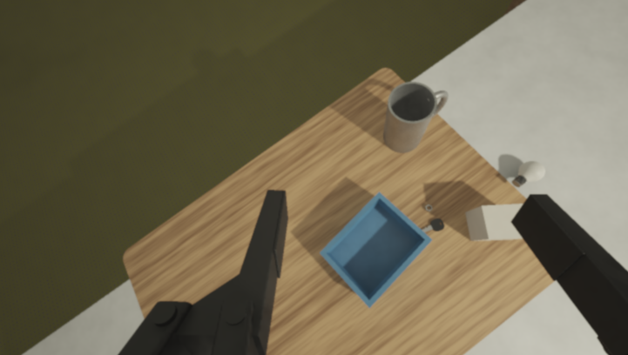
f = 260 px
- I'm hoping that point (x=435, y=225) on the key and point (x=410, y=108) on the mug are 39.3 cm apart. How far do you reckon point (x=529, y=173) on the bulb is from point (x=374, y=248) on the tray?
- 25.6 cm.
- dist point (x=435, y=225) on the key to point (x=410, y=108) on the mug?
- 19.2 cm.
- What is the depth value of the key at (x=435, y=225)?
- 40.7 cm.
